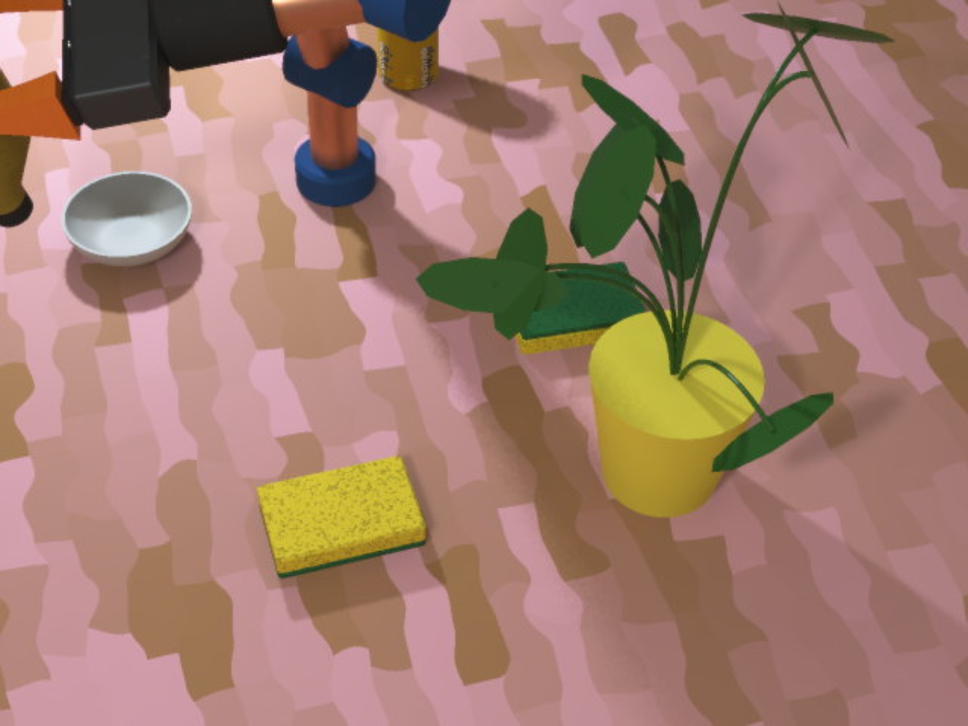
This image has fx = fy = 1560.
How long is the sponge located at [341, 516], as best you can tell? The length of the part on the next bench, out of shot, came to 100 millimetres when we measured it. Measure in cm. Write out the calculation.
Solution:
Depth ≈ 117.3 cm
Edges: (267, 533), (414, 498)
Span in the image = √((414 − 267)² + (533 − 498)²) = 151 px
Physical span = depth × span in the image ÷ focal length = 117.3 × 151 ÷ 1560 = 11.4 cm
